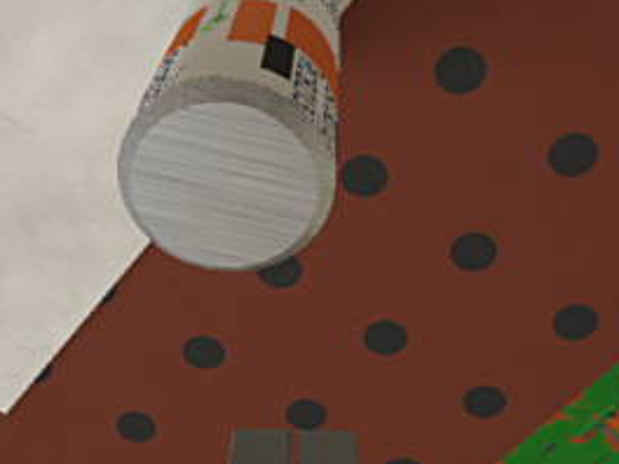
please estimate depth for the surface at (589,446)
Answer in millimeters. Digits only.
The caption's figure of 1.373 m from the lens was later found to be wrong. 1515
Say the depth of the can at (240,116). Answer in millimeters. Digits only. 199
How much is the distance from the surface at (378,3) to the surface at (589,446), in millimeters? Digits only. 1342
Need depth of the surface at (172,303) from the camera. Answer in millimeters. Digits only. 401
